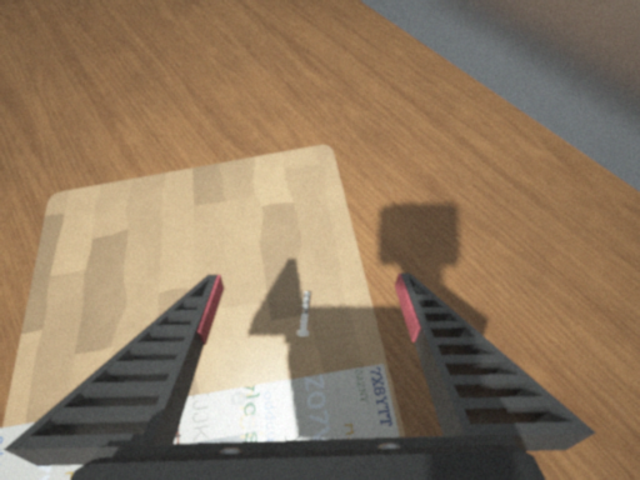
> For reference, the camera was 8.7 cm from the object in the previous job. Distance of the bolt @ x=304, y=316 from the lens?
roughly 20.9 cm
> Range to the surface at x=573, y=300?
roughly 21.2 cm
